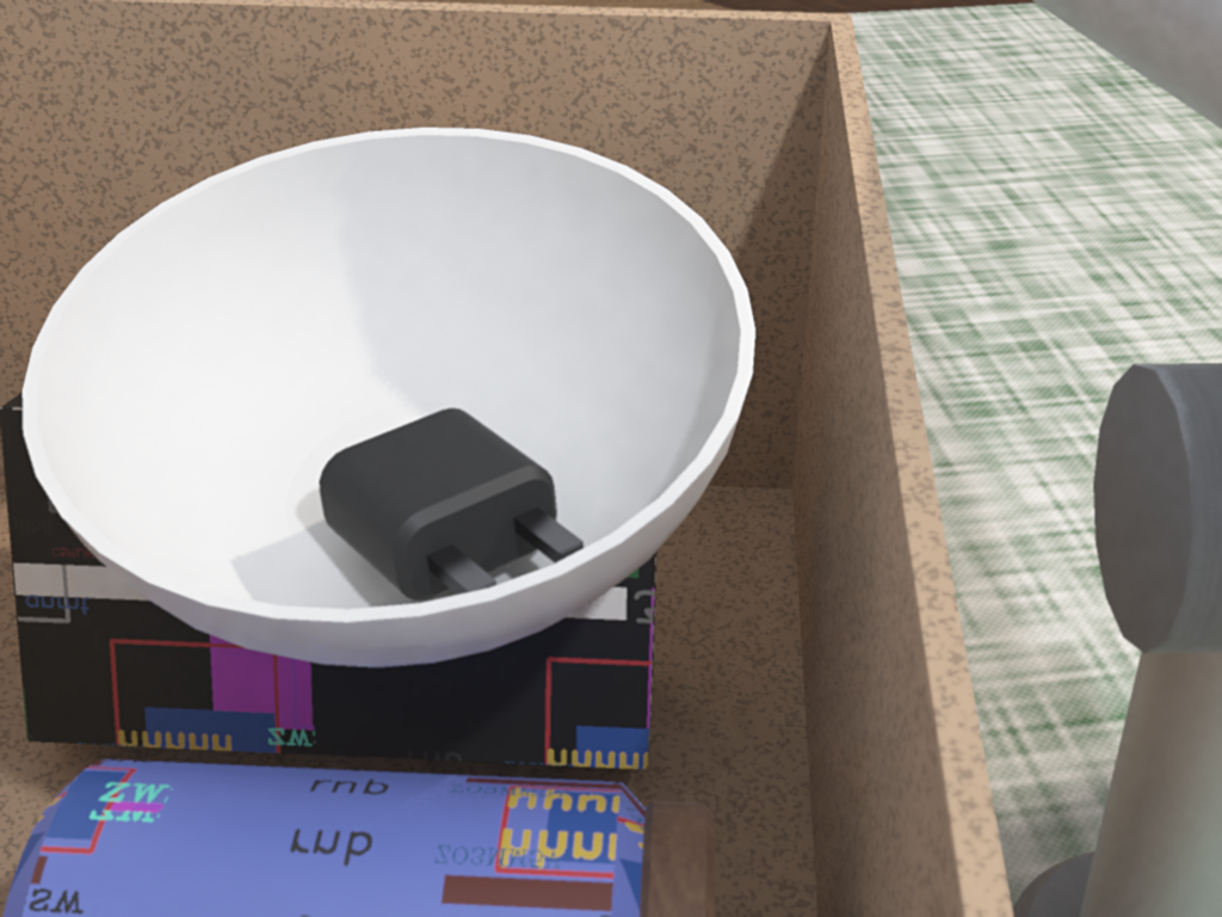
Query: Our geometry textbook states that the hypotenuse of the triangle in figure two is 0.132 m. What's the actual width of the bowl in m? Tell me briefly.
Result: Just about 0.154 m.
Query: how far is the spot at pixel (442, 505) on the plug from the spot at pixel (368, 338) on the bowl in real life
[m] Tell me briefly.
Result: About 0.09 m apart.
